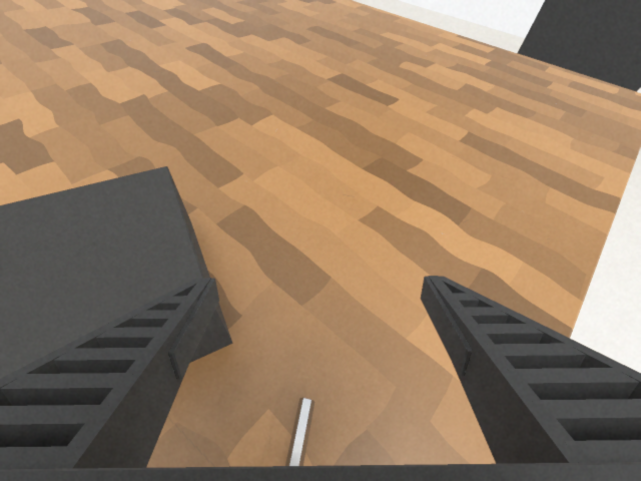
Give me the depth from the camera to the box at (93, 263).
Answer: About 14.6 centimetres
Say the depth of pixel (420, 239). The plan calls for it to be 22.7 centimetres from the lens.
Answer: About 24.4 centimetres
